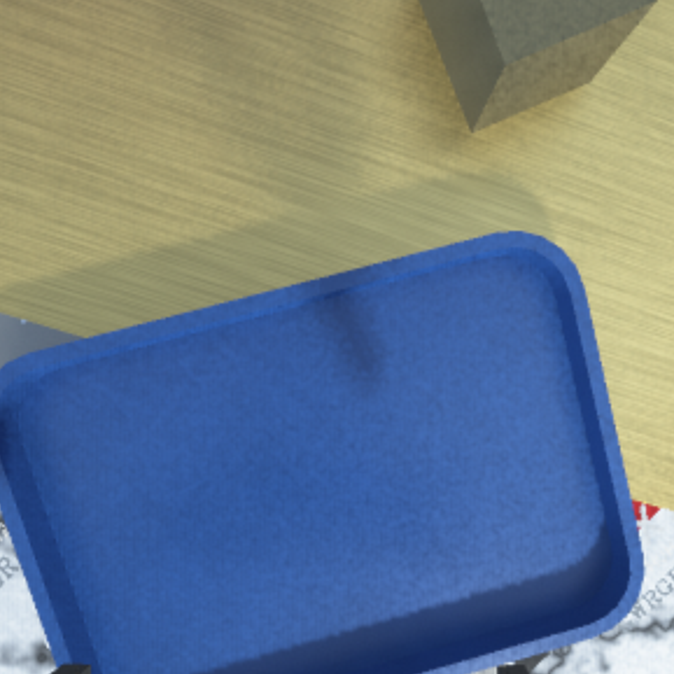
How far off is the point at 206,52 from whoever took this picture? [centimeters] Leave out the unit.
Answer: 23.6
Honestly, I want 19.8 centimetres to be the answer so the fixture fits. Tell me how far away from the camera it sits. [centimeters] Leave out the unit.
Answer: 23.6
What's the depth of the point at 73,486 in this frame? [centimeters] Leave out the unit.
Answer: 22.7
